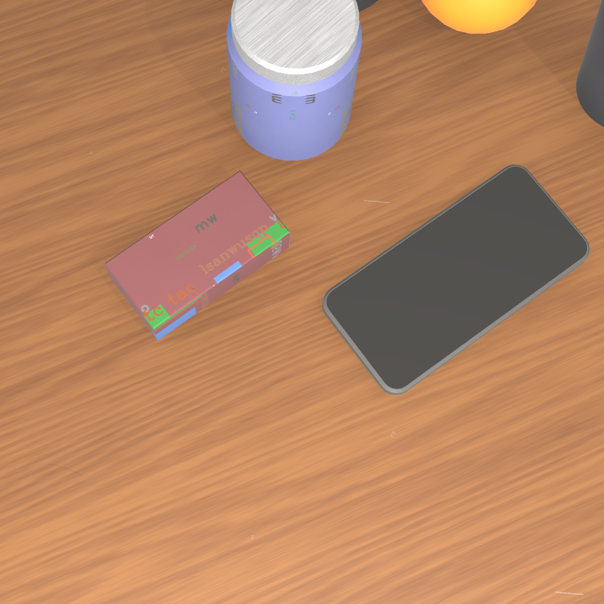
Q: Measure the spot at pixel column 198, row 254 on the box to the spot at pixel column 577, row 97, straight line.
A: Around 25.1 centimeters.
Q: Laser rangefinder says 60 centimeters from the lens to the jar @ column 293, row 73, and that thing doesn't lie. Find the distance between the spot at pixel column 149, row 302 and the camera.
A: Around 64.9 centimeters.
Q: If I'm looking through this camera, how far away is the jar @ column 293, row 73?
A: 60 centimeters.
